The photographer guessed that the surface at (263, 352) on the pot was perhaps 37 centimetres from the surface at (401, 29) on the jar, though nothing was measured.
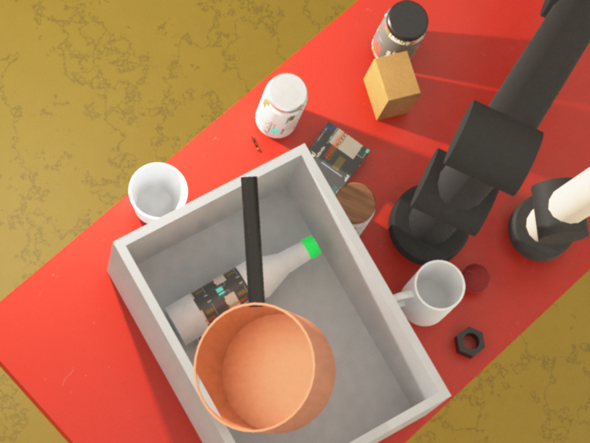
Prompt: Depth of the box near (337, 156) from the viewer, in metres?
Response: 2.77m.

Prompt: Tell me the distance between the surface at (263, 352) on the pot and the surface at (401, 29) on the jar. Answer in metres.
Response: 0.52m.

